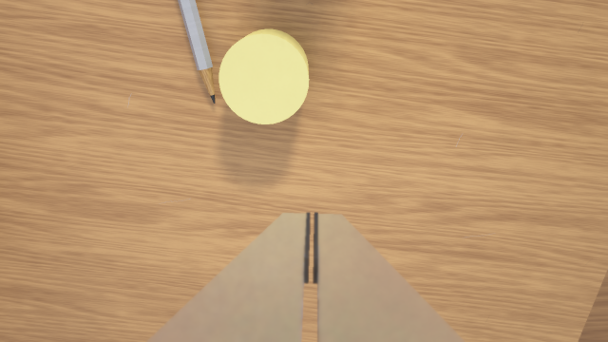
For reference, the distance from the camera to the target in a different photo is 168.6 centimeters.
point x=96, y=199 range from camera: 24.2 centimeters
